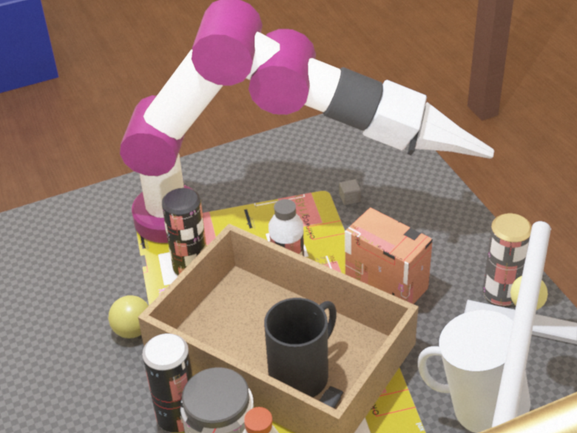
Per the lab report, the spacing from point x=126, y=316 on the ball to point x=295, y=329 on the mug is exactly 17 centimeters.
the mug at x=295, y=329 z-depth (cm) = 96
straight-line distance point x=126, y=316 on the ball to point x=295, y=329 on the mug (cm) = 17
